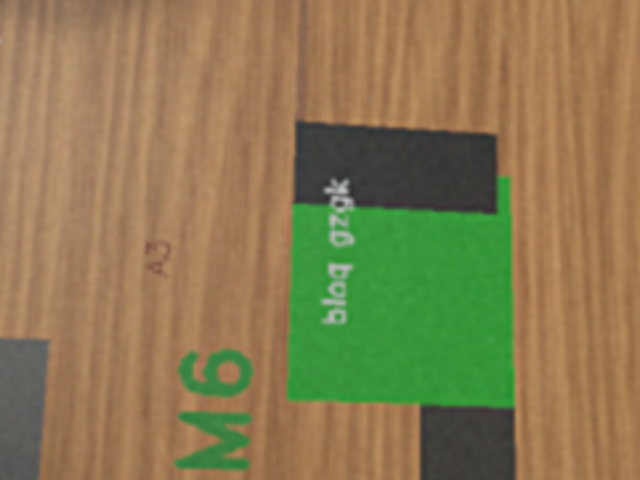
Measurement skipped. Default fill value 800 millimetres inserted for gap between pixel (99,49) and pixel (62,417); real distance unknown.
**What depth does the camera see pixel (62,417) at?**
~217 millimetres

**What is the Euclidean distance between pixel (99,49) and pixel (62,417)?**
~78 millimetres

